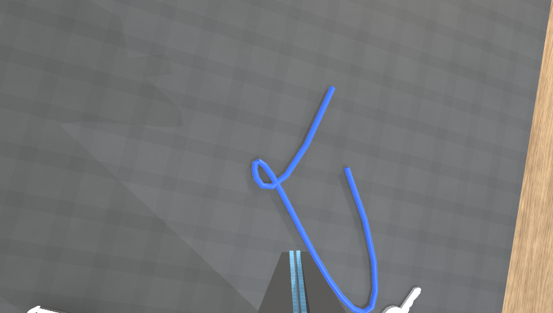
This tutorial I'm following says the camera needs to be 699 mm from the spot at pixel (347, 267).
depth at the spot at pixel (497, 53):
282 mm
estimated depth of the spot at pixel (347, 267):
245 mm
